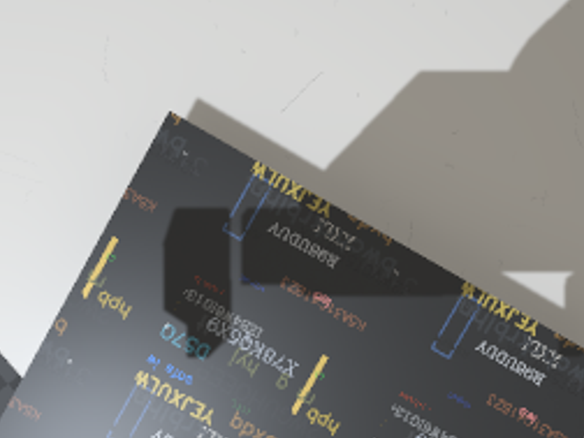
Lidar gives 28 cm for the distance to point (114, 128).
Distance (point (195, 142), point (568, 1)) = 14.9 cm
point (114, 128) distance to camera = 28 cm
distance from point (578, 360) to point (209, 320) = 13.1 cm
